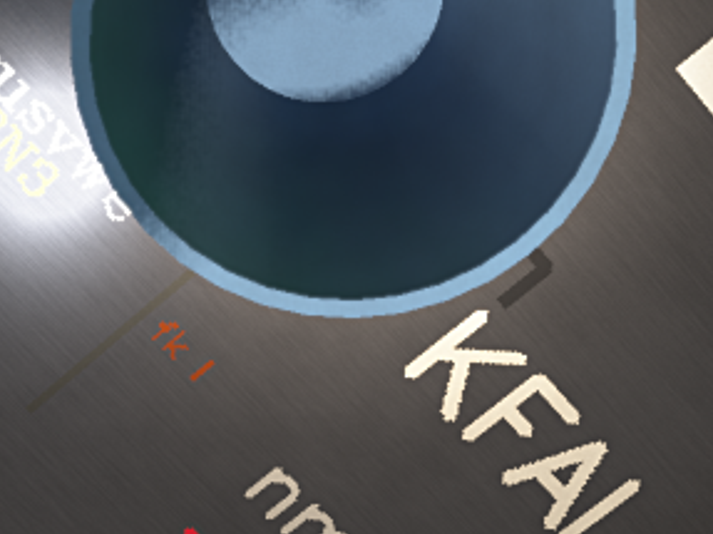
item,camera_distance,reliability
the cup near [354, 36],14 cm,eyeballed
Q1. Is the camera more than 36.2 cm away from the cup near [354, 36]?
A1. Nope.

